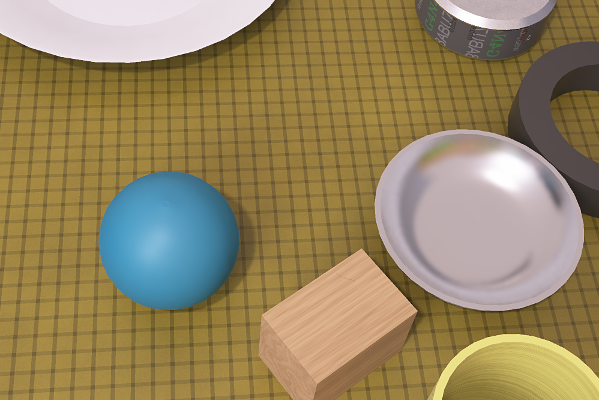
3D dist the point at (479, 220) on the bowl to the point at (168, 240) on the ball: 179 millimetres.
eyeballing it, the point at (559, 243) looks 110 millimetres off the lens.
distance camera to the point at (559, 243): 465 millimetres.
